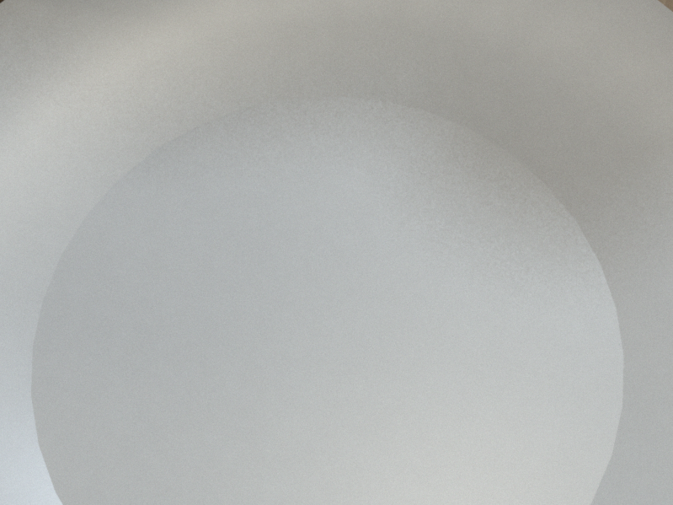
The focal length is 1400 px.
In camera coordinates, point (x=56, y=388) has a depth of 0.295 m.
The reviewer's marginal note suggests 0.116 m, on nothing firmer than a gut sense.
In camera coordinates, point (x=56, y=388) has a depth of 0.295 m.
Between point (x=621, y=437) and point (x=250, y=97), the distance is 0.113 m.
